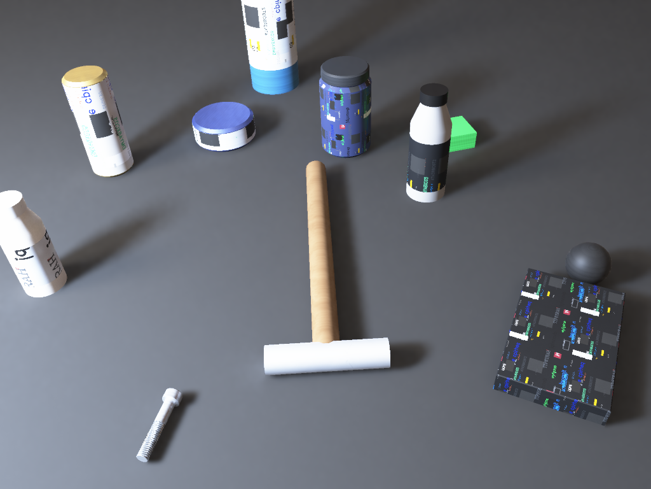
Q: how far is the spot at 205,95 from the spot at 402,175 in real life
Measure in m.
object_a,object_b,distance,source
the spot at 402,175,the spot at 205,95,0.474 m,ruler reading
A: From what you told me, 0.474 m.
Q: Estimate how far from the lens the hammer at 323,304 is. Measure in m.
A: That's 0.715 m.
